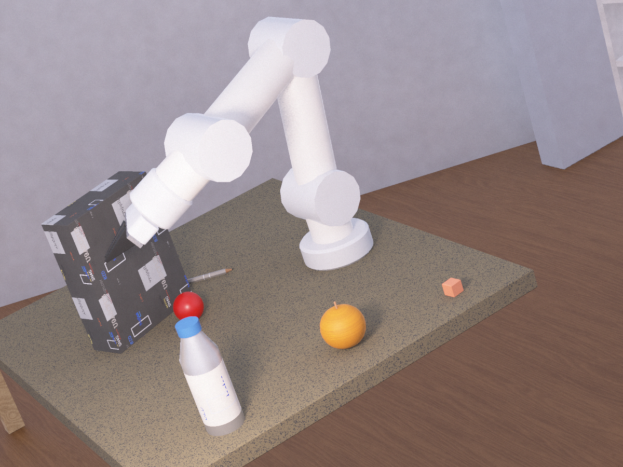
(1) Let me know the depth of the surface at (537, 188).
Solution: Around 4.19 meters.
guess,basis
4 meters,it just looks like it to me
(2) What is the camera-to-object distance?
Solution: The surface at (537, 188) sits about 4.19 meters away.
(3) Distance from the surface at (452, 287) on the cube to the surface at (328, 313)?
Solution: Just about 0.18 meters.
